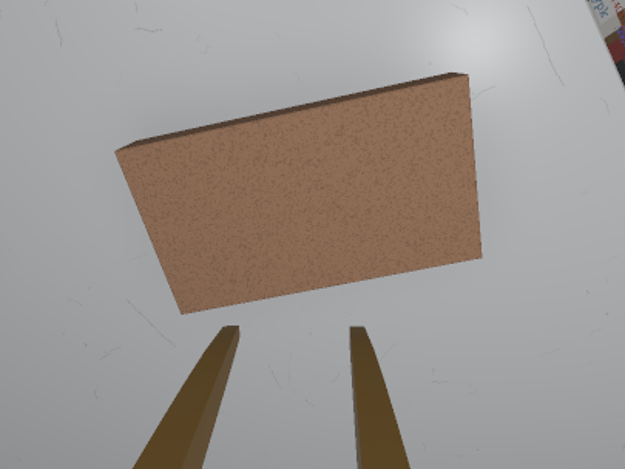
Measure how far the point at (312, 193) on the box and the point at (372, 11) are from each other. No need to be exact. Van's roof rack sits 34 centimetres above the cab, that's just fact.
I'd say 10 centimetres.
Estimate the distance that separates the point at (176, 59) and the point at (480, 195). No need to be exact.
About 19 centimetres.
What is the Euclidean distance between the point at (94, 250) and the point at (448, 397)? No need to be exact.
Estimated: 27 centimetres.
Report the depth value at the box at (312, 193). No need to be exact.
Looks like 21 centimetres.
